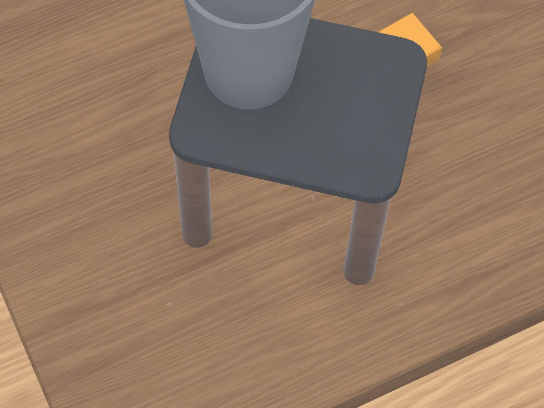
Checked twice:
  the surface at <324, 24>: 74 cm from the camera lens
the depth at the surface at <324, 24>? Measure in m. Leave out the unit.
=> 0.74
